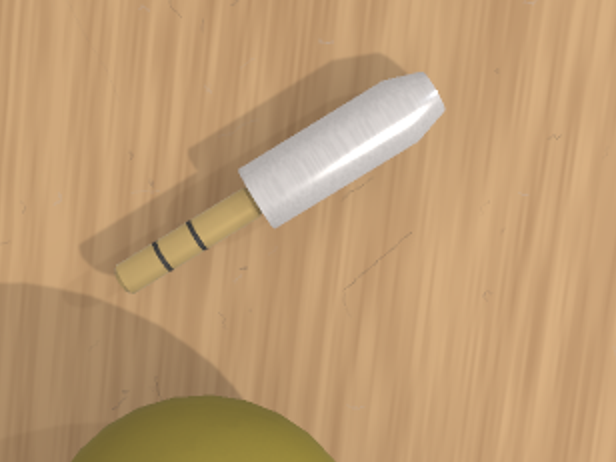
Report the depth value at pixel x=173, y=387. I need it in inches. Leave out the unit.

7.7

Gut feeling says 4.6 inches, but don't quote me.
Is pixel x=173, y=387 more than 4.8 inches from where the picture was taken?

Yes

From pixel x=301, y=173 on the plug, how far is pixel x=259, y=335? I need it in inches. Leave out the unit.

1.4

